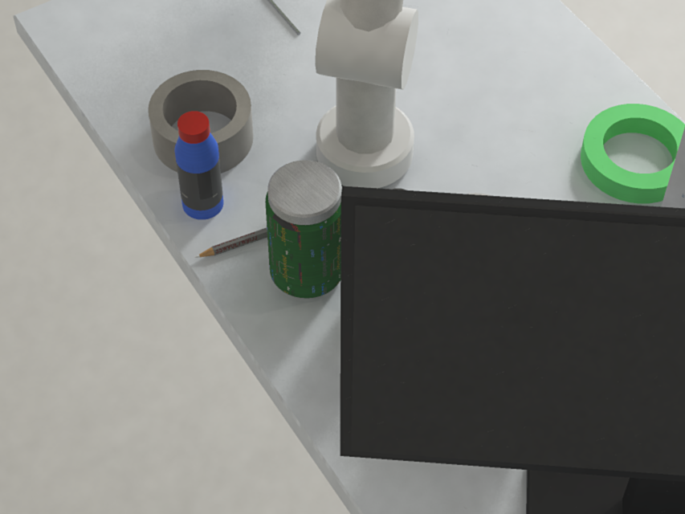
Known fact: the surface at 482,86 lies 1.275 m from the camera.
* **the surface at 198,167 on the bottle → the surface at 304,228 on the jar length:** 0.12 m.
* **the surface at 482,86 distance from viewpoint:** 1.275 m.
